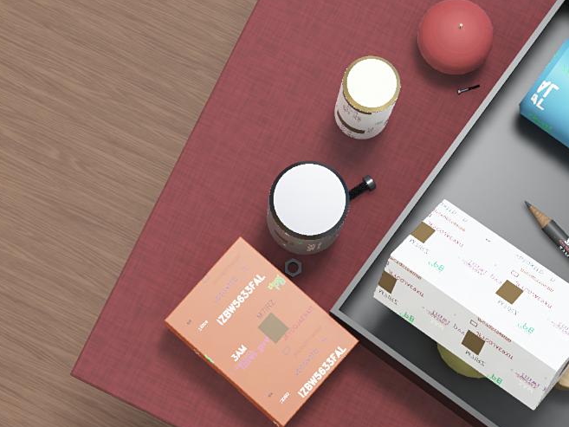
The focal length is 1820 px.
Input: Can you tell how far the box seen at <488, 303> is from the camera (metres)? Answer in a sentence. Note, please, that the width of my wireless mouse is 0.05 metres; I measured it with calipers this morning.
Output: Seen from the camera, the box seen at <488, 303> lies at a depth of 1.61 metres.
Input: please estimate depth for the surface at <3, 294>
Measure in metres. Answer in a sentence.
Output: The surface at <3, 294> is at a depth of 2.48 metres.
